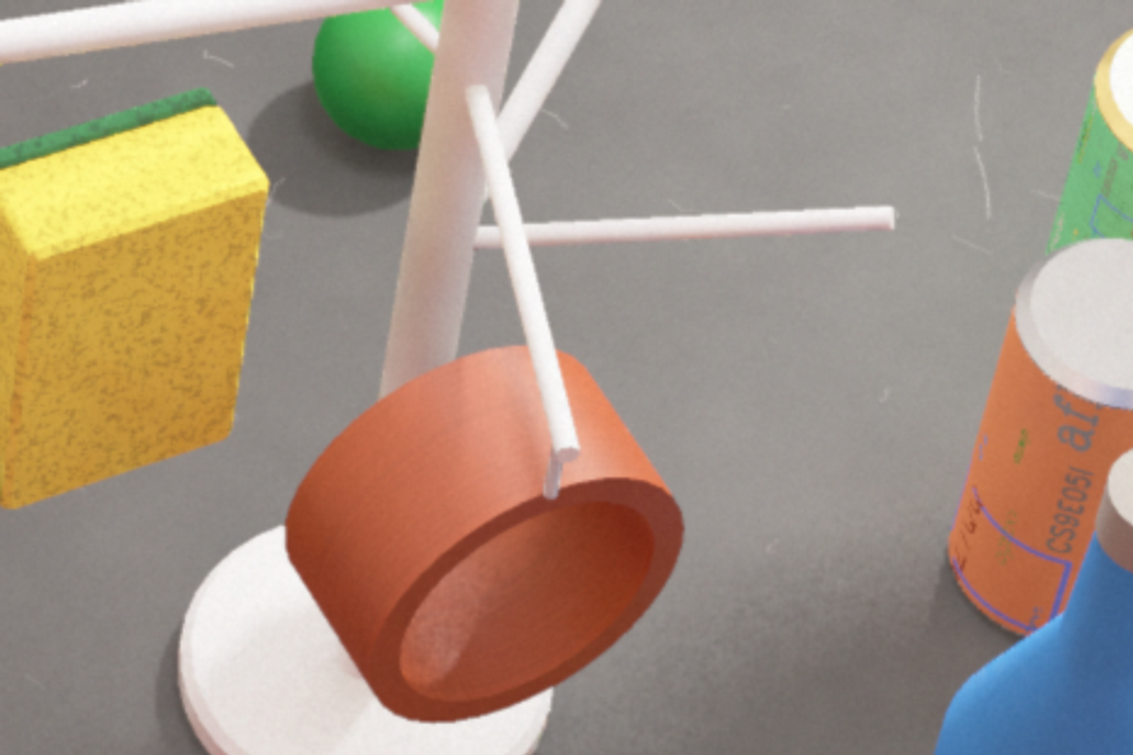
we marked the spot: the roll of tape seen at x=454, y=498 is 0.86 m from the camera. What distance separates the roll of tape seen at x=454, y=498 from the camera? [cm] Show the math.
Distance from the camera ~ 86.0 cm (as stated)
No estimate is needed, so the answer is 86.0 cm.
